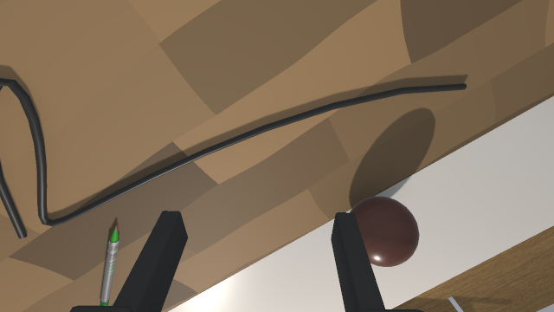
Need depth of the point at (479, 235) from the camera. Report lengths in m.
0.366 m
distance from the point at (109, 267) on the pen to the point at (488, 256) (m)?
0.536 m
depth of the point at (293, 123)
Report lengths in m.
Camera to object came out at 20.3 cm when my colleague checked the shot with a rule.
0.203 m
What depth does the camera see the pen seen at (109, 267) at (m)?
0.24 m
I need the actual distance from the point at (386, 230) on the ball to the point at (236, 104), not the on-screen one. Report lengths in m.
0.165 m
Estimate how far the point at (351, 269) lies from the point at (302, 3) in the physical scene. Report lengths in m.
0.152 m
